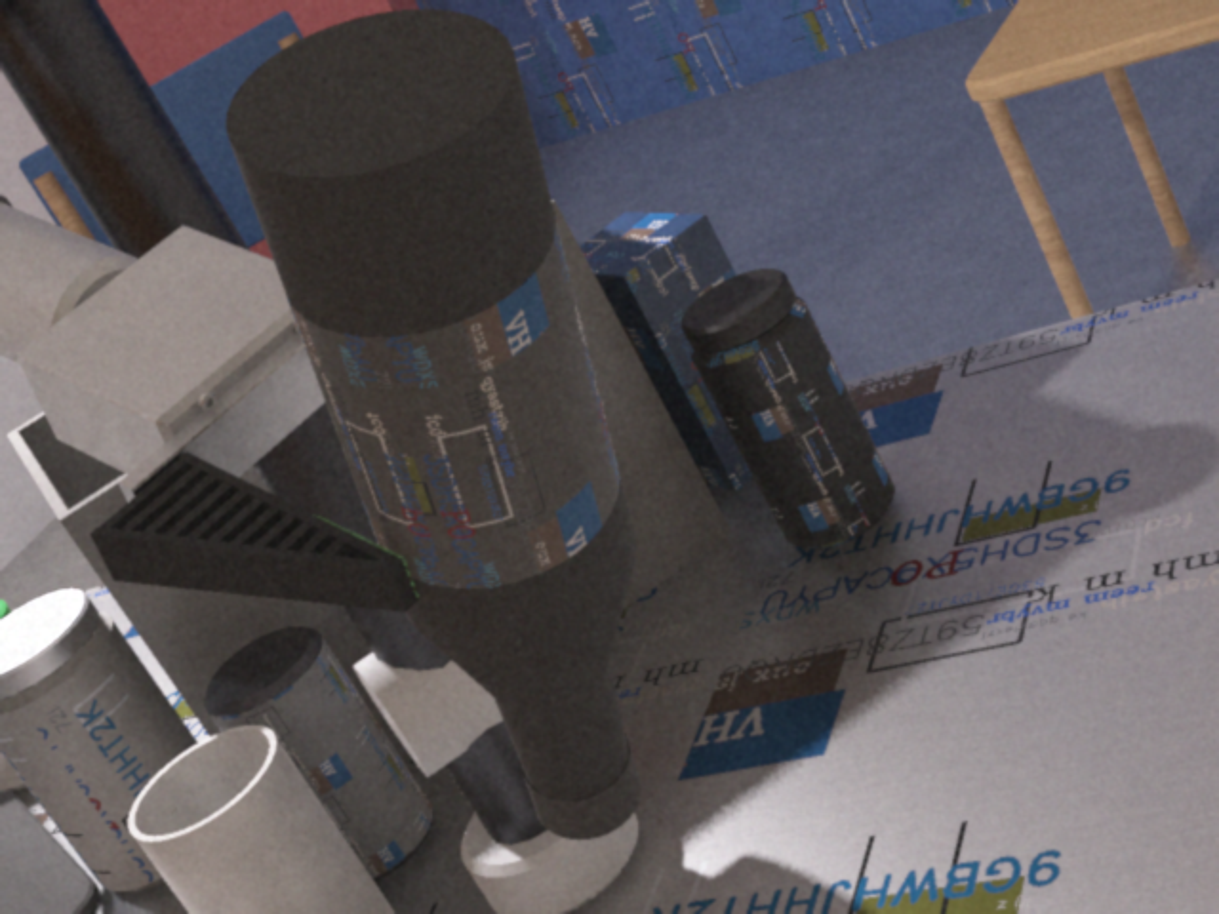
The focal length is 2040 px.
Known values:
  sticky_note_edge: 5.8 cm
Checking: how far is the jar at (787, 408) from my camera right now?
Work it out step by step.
Real span ≈ 15.1 cm
Edge pixels: (723, 281), (852, 538)
Apparent span = √((852 − 723)² + (538 − 281)²) = 288 px
Depth = focal length × real span ÷ apparent span = 2040 × 15.1 ÷ 288 = 107.0 cm
